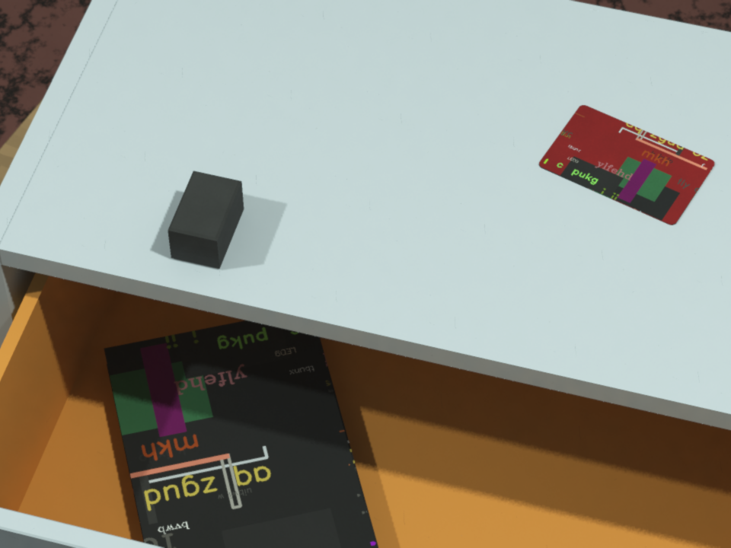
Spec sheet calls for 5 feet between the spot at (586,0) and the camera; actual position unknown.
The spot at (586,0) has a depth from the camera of 10 feet.
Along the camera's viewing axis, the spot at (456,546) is 4 feet out.
